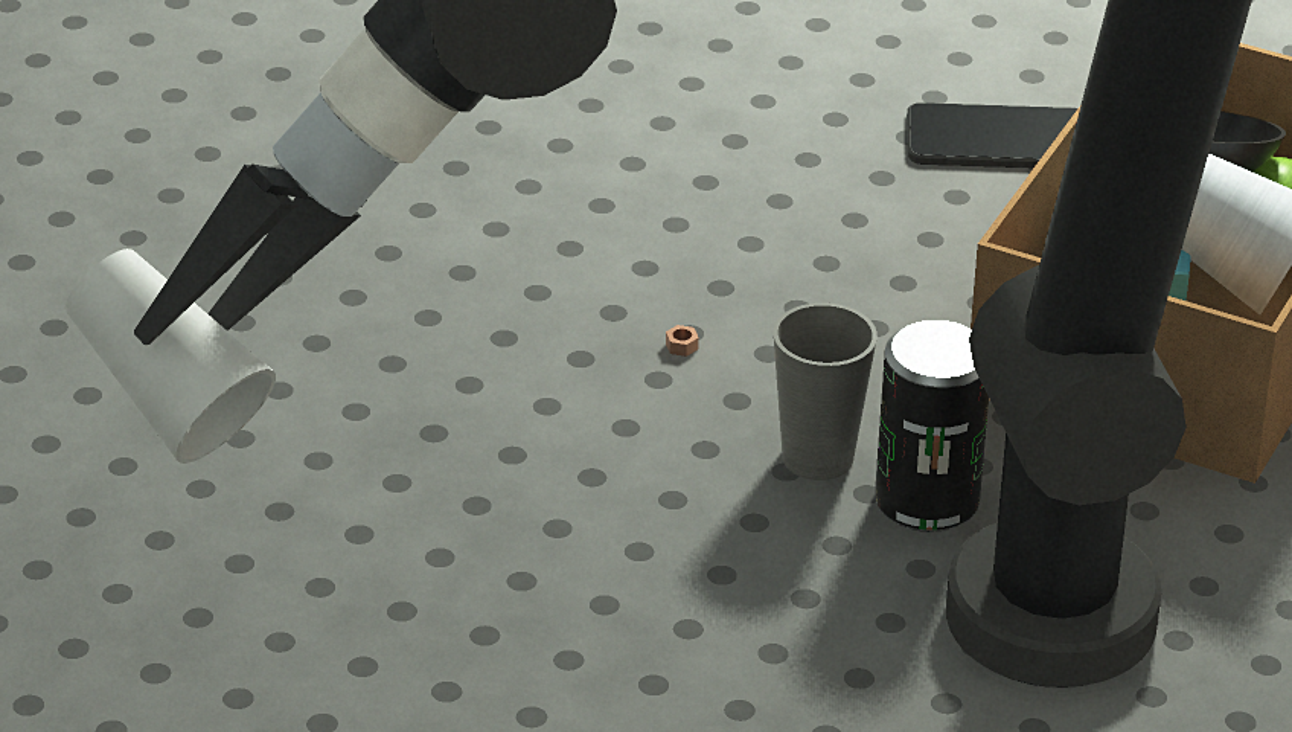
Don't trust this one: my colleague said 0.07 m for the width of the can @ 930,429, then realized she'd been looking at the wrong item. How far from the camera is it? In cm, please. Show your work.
Real size ≈ 6.5 cm
Edge pixels: (879, 422), (984, 429)
Apparent size = √((984 − 879)² + (429 − 422)²) = 105 px
Focal length ≈ 4180 px
Distance from the camera = focal length × real size / apparent size = 4180 × 6.5 / 105 = 258.8 cm
